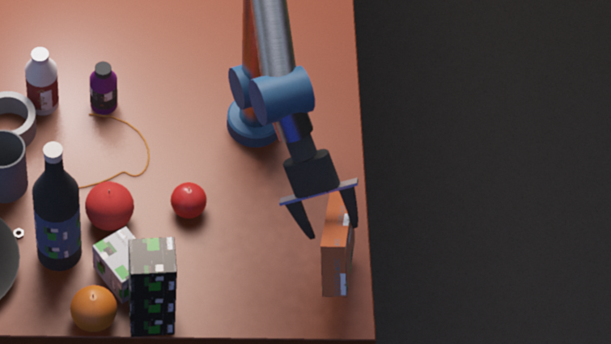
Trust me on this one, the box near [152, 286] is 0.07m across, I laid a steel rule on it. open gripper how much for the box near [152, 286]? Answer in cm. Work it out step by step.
Real size = 7.0 cm (your figure)
Answer: 7.0 cm
